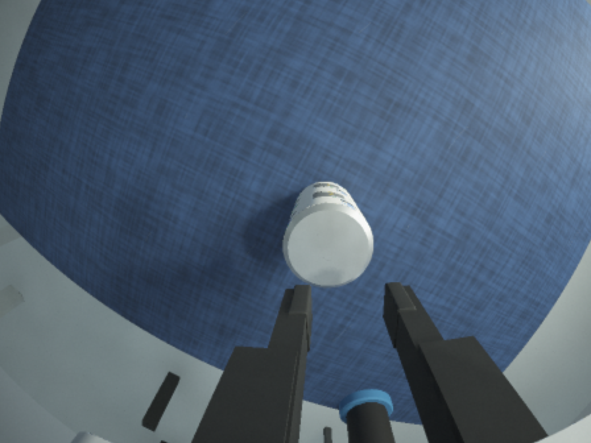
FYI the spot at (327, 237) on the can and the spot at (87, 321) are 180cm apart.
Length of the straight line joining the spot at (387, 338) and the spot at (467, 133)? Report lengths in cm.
25cm.

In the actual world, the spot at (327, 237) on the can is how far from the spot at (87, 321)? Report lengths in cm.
180cm.

